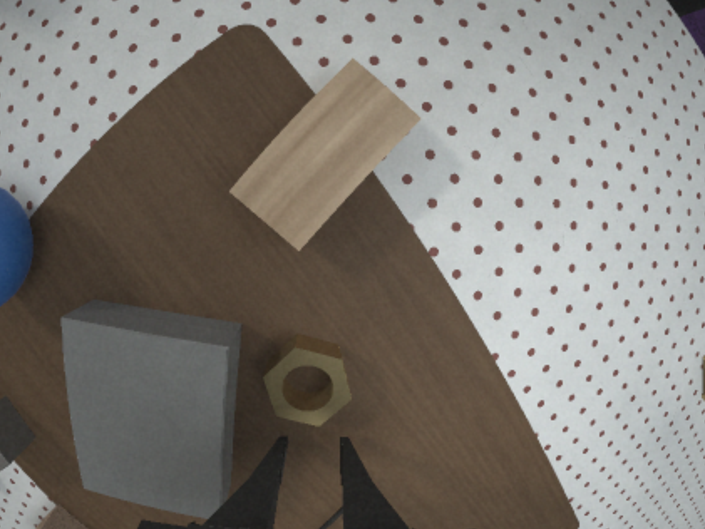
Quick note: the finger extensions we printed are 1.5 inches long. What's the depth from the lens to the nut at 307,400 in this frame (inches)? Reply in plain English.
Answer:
In camera coordinates, the nut at 307,400 has a depth of 6.5 inches.
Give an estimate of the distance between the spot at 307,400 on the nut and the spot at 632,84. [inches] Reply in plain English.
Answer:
The 3D distance between the spot at 307,400 on the nut and the spot at 632,84 comes to 8.9 inches.
